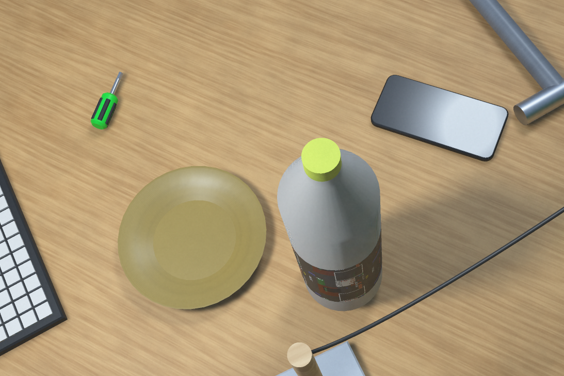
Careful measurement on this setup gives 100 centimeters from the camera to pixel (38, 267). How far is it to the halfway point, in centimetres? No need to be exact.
That comes to 50 centimeters.
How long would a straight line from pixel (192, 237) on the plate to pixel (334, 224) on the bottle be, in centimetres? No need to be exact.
It comes to 34 centimeters.
